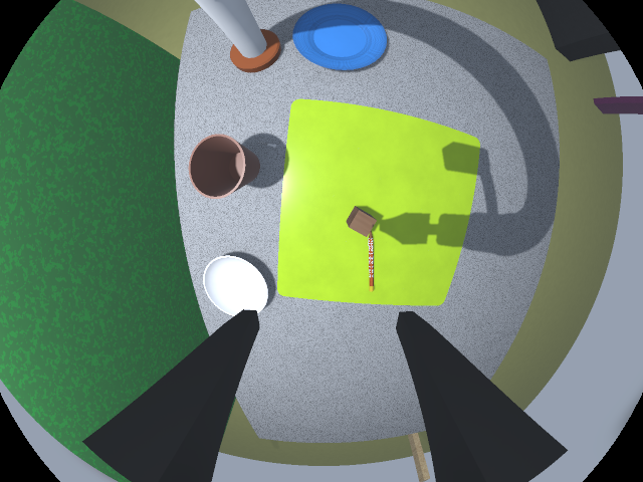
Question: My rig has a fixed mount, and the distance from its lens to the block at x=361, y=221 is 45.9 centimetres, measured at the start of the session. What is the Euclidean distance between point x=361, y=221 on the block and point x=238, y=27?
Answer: 46.4 centimetres

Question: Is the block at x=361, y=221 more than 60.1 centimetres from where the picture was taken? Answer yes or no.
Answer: no

